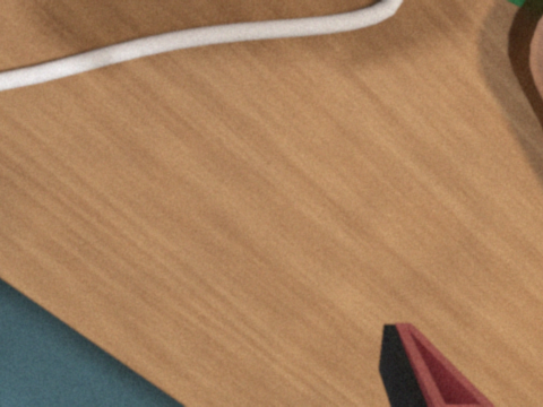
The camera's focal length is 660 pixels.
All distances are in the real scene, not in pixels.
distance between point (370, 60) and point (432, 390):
7in
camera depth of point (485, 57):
10in
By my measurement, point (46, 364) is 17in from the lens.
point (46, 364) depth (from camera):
17in
